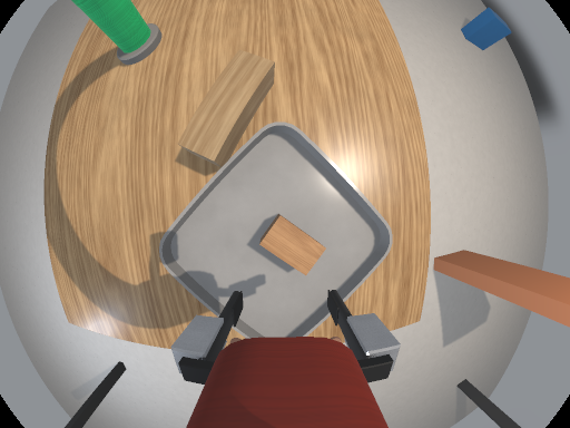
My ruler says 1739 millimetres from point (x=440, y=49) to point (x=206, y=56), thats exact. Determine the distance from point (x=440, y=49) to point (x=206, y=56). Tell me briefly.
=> I'll go with the given 1739 millimetres.
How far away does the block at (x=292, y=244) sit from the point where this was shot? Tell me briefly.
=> 178 millimetres from the camera.
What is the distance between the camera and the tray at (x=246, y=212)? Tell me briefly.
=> The depth is 204 millimetres.
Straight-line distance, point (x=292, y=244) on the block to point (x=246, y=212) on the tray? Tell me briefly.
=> 58 millimetres
